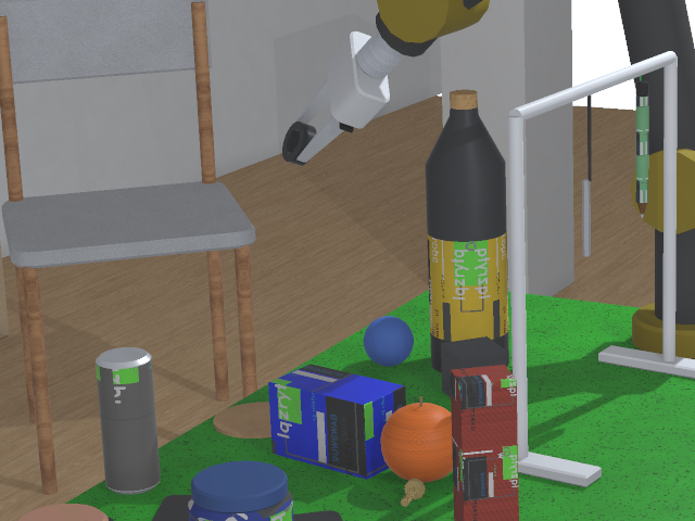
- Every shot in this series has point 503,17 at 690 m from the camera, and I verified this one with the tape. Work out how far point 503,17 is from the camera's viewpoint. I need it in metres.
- 690 m can't be right. It looks like about 4.27 m.
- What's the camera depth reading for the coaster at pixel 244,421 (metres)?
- 2.02 m
